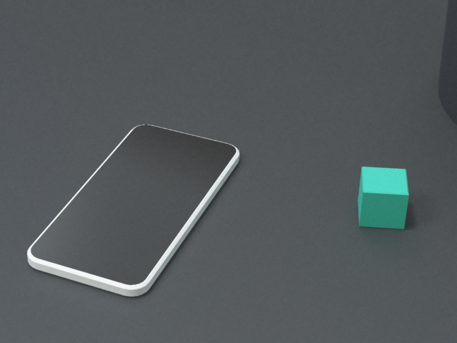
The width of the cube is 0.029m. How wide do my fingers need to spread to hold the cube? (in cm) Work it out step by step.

Real size ≈ 2.9 cm (given)
There's nothing to calculate: the width is 2.9 cm.
